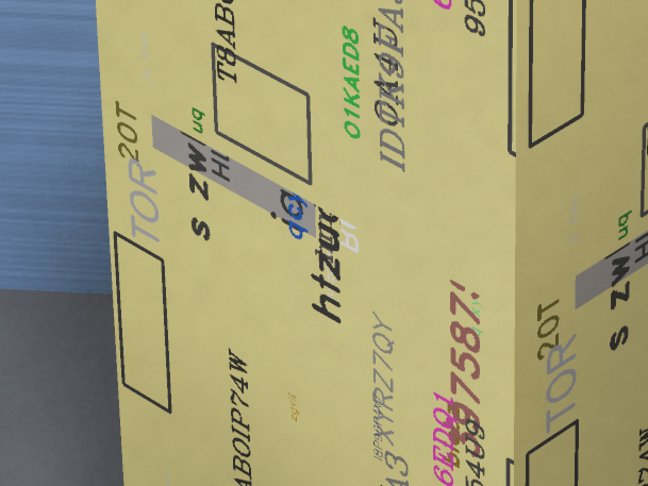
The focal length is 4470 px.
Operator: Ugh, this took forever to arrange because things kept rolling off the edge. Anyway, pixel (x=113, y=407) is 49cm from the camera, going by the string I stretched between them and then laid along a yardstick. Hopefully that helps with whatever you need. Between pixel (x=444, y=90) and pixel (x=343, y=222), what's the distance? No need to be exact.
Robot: About 2cm
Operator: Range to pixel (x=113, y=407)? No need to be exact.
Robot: 49cm
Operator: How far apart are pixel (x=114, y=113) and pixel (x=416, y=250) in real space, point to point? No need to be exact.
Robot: About 4cm
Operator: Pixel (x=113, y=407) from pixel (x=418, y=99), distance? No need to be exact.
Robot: About 14cm
